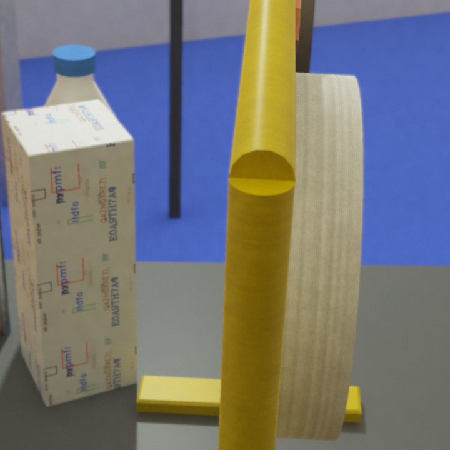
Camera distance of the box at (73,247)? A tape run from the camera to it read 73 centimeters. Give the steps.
Depth ~ 73.0 cm (given)
So the depth is 73.0 cm.
